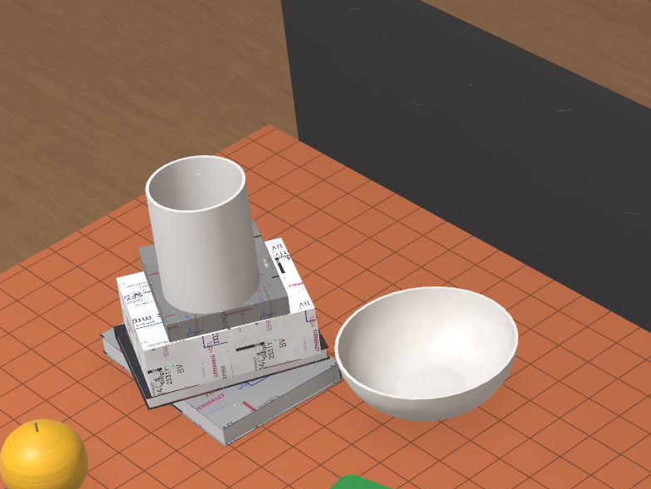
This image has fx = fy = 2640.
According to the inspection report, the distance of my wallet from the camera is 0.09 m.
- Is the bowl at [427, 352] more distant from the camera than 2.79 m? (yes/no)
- no
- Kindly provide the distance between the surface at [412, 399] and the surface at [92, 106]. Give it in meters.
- about 2.24 m
